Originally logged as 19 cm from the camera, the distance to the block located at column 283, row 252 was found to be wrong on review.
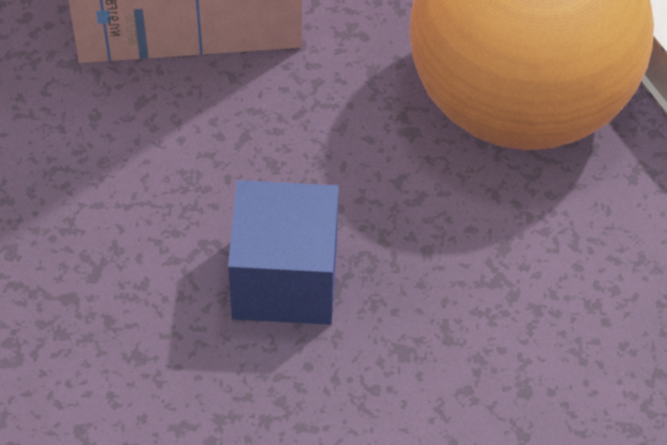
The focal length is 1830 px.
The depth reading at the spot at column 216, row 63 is 51.3 cm.
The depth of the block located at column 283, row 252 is 44.9 cm.
